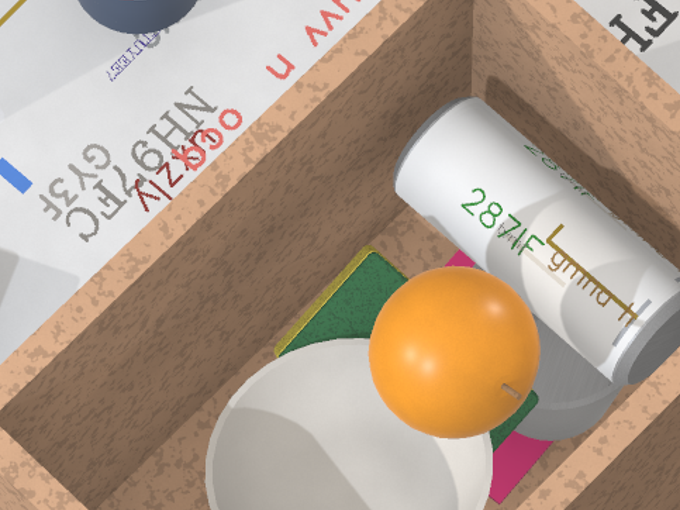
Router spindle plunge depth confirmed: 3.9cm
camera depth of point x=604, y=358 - 228cm.
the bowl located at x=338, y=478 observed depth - 227cm.
